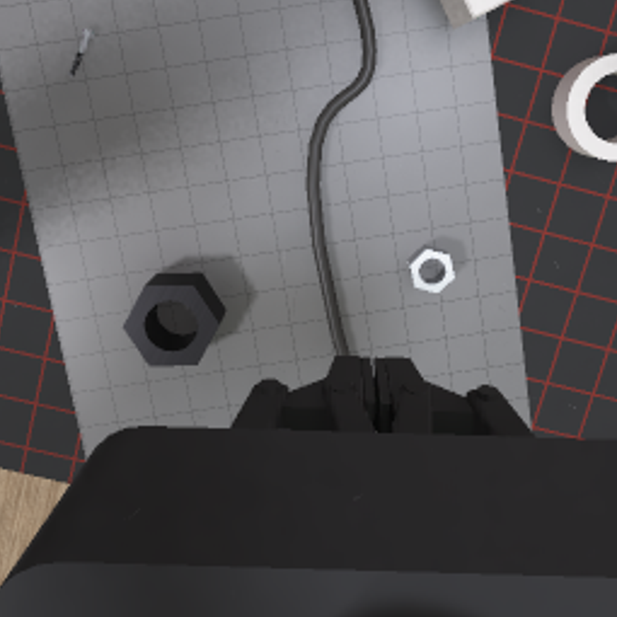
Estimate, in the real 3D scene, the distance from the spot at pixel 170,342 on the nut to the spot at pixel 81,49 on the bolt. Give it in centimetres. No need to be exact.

14 centimetres

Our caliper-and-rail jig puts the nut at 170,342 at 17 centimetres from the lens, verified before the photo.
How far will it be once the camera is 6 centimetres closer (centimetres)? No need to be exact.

11 centimetres

